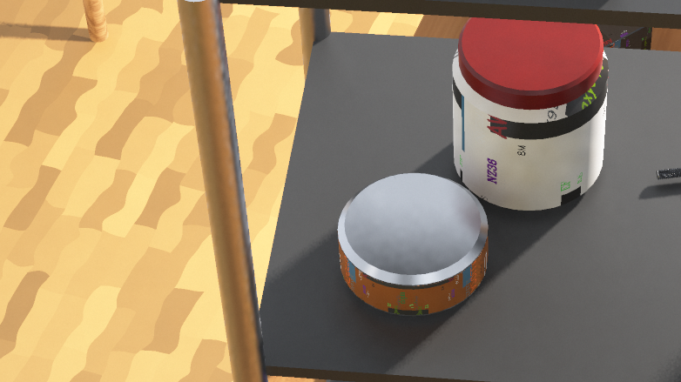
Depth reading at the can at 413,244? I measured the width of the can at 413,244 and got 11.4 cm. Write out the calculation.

True span ≈ 11.4 cm (given)
Edge pixels: (339, 244), (488, 244)
Apparent span = 488 - 339 = 149 px
Focal length ≈ 2140 px
Distance = focal length · true span / apparent span = 2140 · 11.4 / 149 = 163.7 cm
